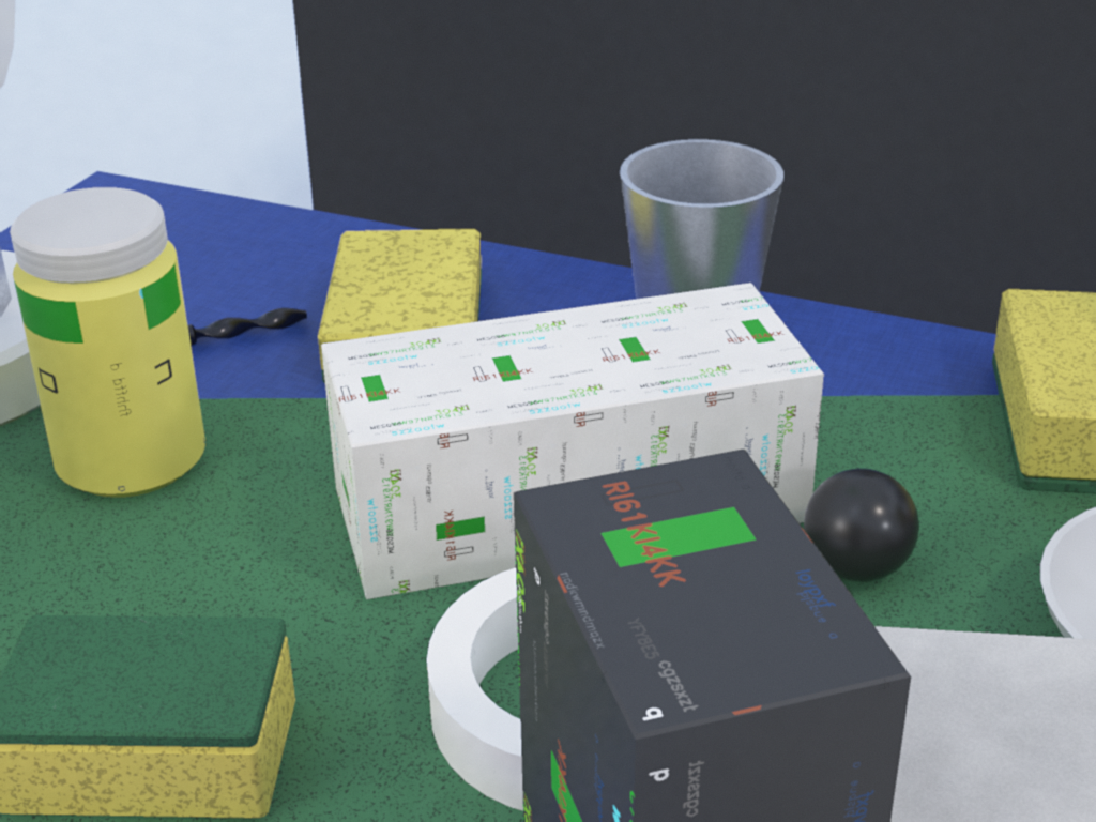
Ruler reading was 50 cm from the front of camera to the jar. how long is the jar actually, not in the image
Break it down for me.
Distance ≈ 50.0 cm (from the question)
Endpoints: (82, 190), (133, 495)
Apparent size = √((133 − 82)² + (495 − 190)²) = 309 px
Focal length ≈ 1610 px
True size = distance × apparent size / focal length = 50.0 × 309 / 1610 = 9.6 cm
